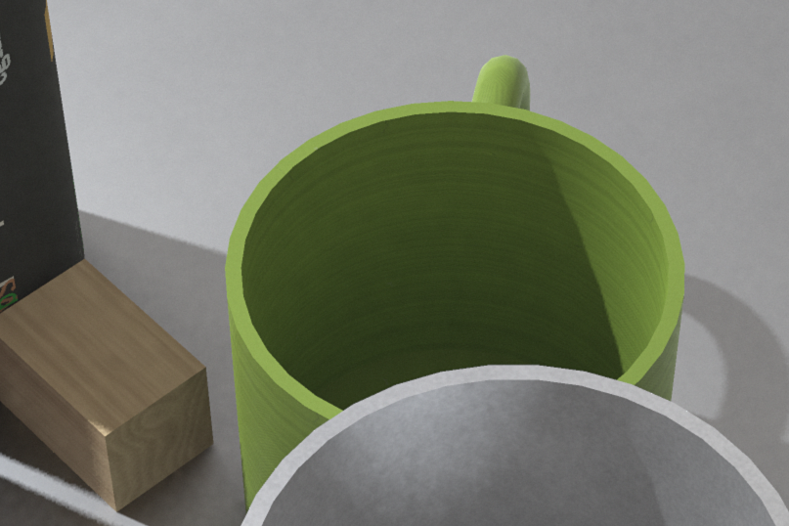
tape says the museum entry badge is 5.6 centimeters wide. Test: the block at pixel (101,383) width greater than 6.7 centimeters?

nope

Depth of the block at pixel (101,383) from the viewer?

53.5 centimeters

